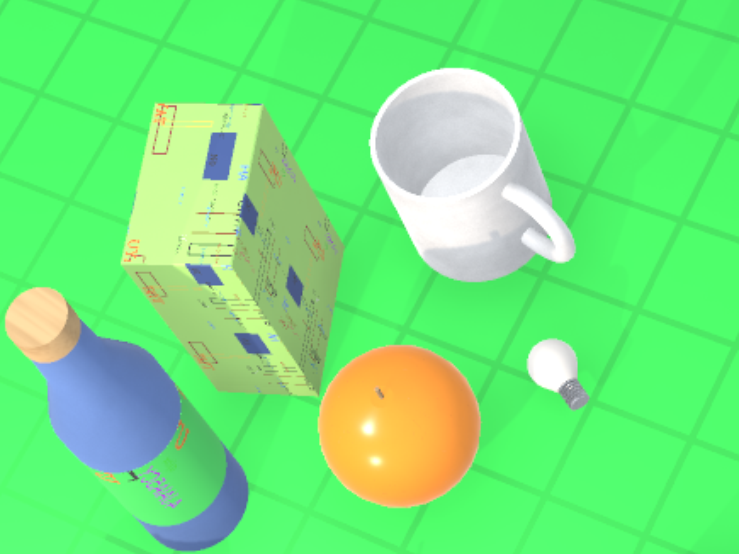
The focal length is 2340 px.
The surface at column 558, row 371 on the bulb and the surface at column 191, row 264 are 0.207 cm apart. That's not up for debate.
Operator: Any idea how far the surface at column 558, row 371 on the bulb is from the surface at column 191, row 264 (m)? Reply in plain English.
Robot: About 0.207m, going by the photo. Is 0.207 cm a typo?
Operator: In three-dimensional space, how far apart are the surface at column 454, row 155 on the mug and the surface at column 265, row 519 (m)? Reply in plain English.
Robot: About 0.226m, straight-line.
